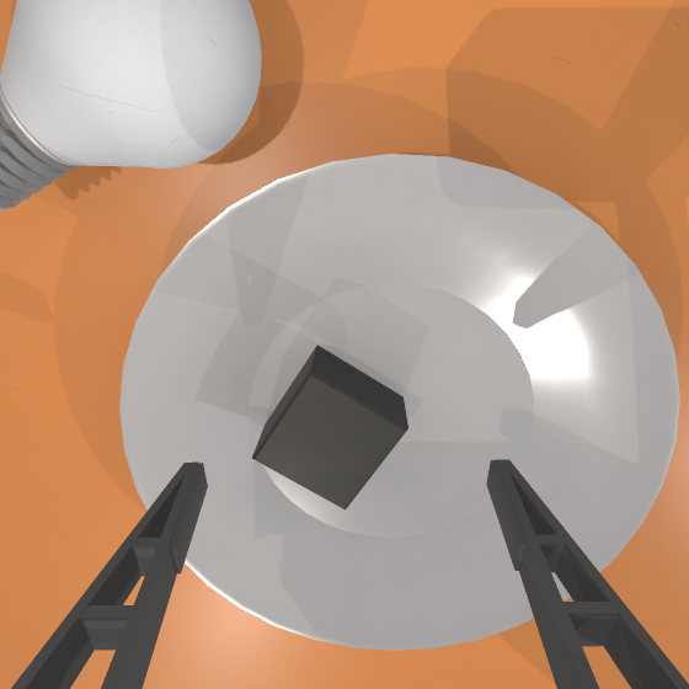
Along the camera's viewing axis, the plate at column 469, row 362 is 6.8 in out.
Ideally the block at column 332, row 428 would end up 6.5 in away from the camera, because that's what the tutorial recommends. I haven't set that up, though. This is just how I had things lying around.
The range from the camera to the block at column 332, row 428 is 6.1 in.
